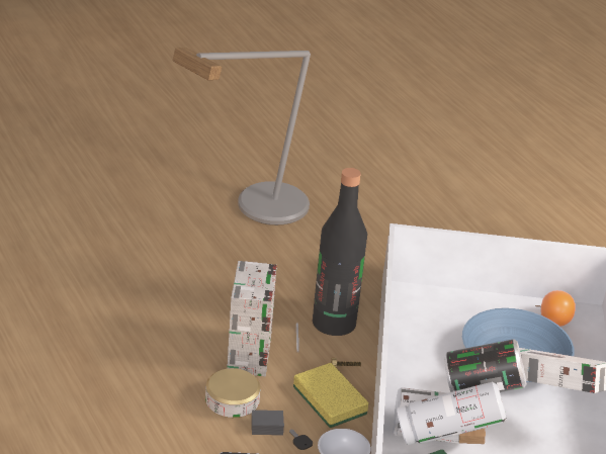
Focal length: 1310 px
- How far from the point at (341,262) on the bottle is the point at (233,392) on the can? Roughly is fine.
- 1 foot
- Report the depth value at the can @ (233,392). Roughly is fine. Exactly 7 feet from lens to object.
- 7 feet
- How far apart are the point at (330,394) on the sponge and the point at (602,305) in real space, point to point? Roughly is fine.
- 2 feet
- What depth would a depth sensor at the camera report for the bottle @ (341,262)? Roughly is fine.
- 7 feet
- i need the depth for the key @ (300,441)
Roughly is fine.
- 7 feet
